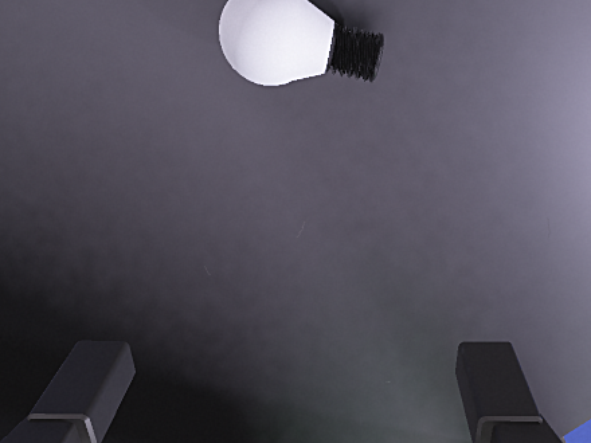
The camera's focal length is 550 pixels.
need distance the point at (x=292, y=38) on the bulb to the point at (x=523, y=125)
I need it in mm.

155

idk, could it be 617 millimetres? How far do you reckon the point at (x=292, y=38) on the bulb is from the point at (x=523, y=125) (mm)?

155

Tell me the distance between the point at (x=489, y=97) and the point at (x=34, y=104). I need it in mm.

267

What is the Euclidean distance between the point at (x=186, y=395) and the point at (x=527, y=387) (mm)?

428

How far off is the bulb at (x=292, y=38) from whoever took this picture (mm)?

257

